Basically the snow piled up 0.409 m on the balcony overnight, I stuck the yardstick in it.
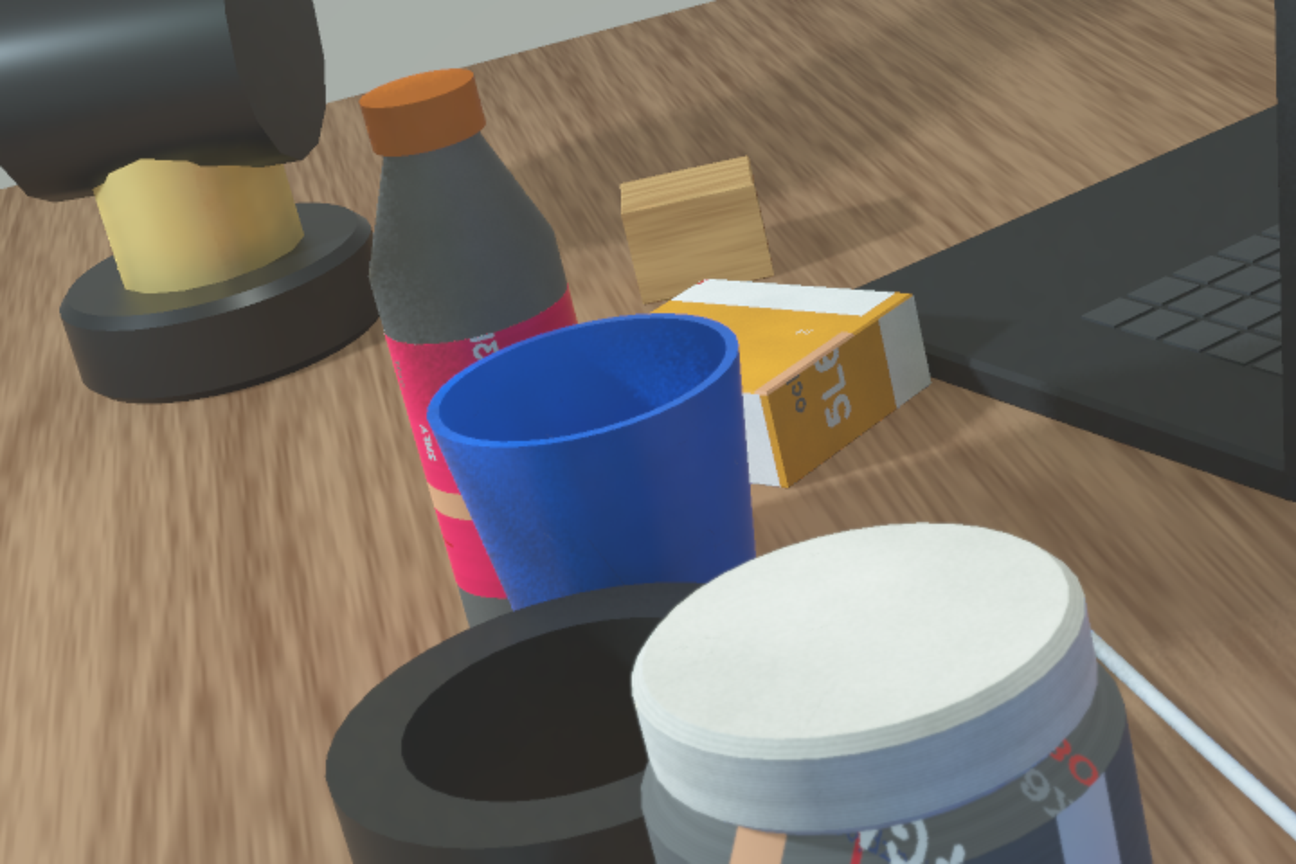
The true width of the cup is 0.071 m.
